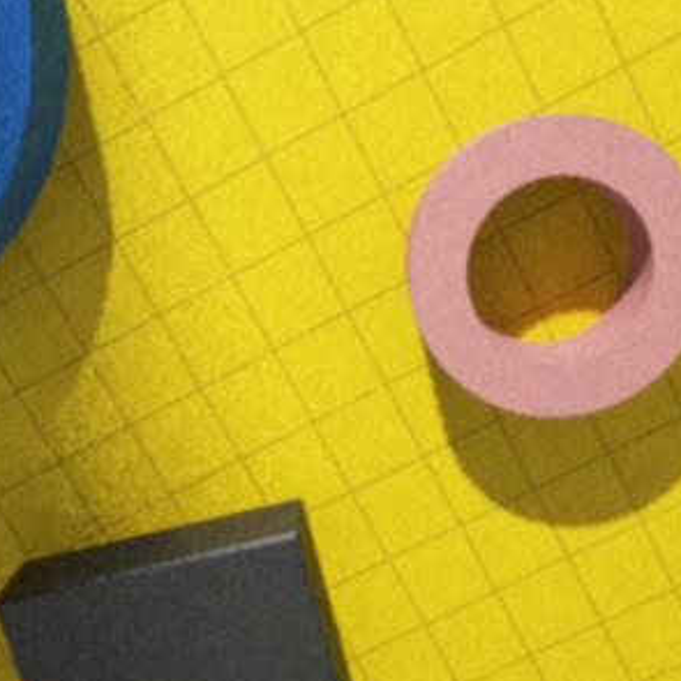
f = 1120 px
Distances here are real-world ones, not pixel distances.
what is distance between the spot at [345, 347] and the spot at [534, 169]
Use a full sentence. The distance from the spot at [345, 347] to the spot at [534, 169] is 2 inches.
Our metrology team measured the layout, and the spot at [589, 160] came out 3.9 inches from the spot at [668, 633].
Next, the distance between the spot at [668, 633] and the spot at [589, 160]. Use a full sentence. The vector from the spot at [668, 633] to the spot at [589, 160] has a length of 3.9 inches.
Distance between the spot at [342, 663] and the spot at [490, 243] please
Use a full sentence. In the real scene, the spot at [342, 663] and the spot at [490, 243] are separated by 3.4 inches, point to point.
